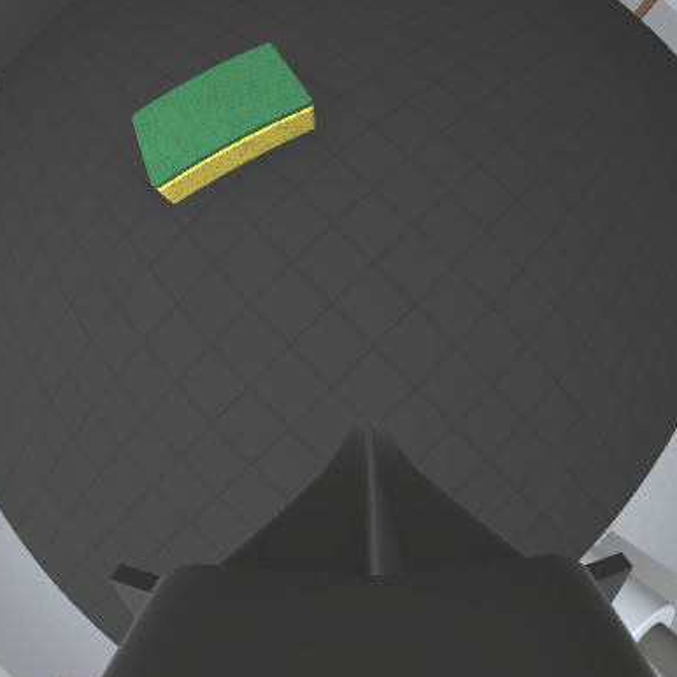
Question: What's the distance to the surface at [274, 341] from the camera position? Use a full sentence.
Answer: The range from the camera to the surface at [274, 341] is 21.1cm.

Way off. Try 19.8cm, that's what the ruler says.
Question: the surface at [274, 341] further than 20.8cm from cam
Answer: No

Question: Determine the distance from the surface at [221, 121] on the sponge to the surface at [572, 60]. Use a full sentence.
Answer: The segment joining the surface at [221, 121] on the sponge and the surface at [572, 60] has a length of 31.6cm.

